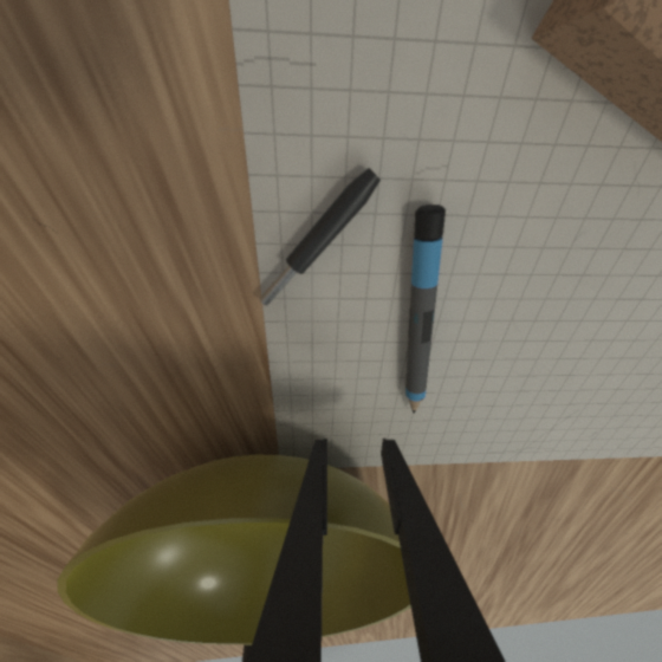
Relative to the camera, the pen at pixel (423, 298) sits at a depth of 0.1 meters.
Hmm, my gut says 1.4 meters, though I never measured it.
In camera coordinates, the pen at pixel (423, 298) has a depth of 0.1 meters.
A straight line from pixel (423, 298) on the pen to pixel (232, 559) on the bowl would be 0.22 meters long.
